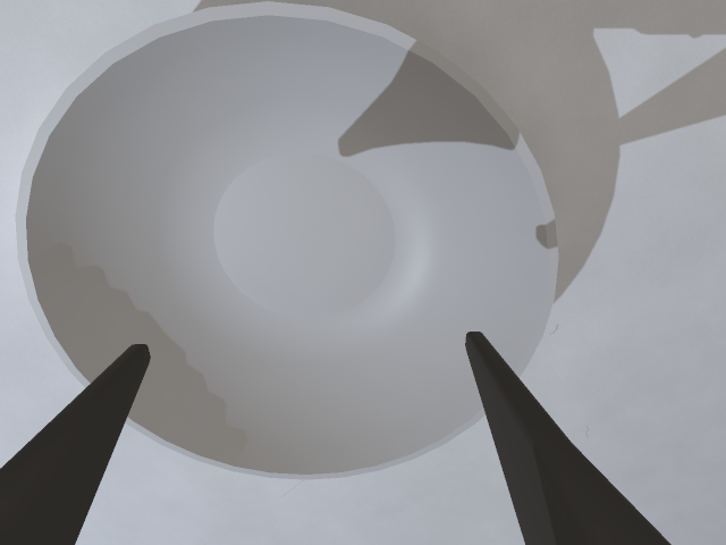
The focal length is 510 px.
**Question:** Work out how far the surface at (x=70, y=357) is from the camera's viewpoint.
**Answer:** Approx. 176 millimetres

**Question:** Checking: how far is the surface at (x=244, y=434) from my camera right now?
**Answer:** Approx. 209 millimetres

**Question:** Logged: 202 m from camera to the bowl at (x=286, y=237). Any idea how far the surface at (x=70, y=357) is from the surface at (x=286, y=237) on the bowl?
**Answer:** Approx. 86 millimetres

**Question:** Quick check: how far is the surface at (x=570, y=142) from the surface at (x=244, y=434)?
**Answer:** Approx. 170 millimetres

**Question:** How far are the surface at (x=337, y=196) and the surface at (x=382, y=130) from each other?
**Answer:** Approx. 32 millimetres

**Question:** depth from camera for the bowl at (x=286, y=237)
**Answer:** 202 m can't be right. It looks like about 202 millimetres.

